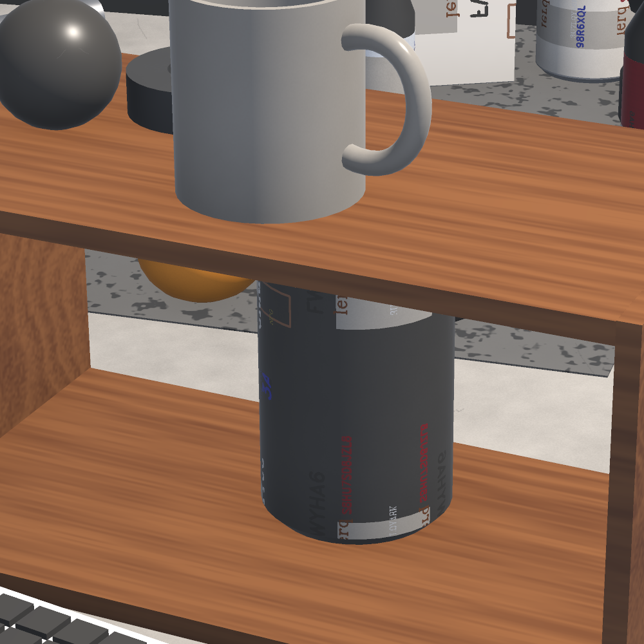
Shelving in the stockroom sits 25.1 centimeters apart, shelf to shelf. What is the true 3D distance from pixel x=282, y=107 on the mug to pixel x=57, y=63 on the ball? From pixel x=282, y=107 on the mug to pixel x=57, y=63 on the ball it is 12.8 centimeters.
